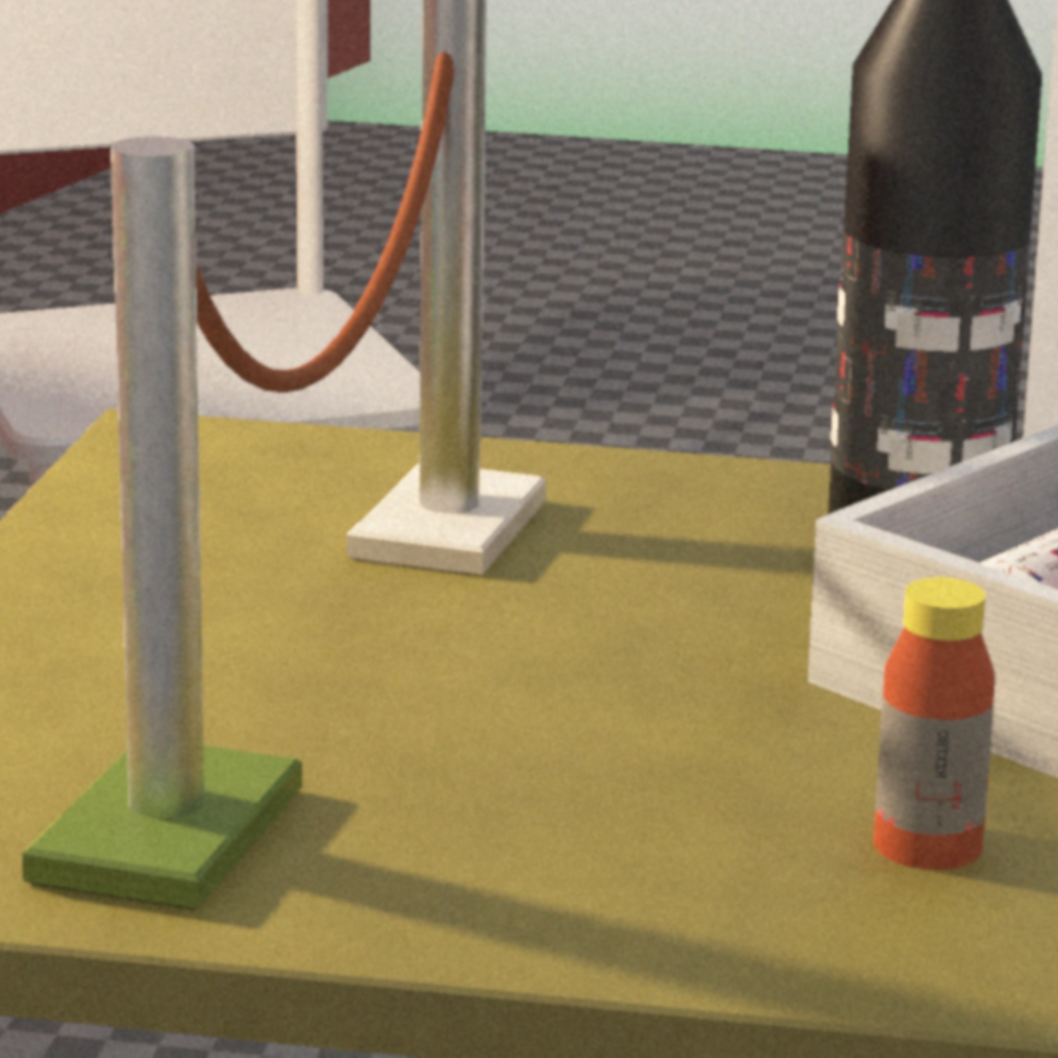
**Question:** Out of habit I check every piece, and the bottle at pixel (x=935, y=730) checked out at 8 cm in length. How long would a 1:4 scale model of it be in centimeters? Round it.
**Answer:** 2 cm

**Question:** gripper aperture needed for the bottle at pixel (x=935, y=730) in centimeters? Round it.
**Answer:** 3 cm

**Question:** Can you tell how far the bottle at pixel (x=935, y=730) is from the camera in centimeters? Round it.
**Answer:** 81 cm

